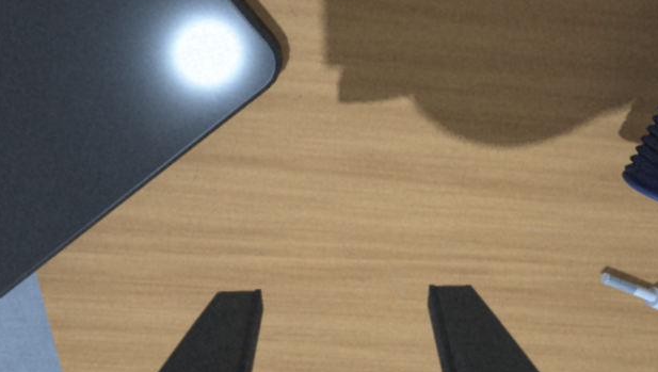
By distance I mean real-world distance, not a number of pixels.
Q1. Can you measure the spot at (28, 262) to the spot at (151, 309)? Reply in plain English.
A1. Close to 1.8 inches.

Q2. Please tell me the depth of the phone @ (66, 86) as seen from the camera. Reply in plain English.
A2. Somewhere near 5.7 inches.

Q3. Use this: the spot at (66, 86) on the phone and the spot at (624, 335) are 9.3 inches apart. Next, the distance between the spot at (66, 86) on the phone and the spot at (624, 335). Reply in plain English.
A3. 9.3 inches

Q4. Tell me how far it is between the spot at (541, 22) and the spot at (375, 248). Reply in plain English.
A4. It comes to 3.9 inches.

